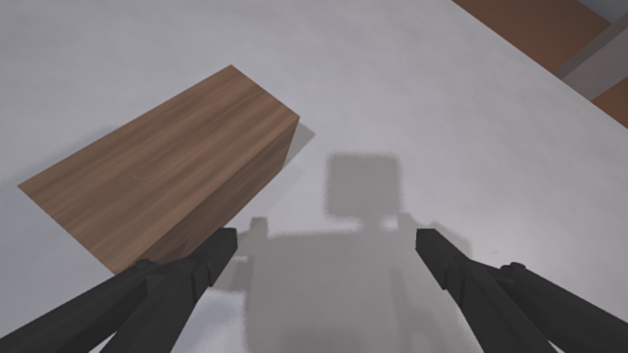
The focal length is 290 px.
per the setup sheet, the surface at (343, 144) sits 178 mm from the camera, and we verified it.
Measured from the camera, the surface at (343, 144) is 178 mm away.
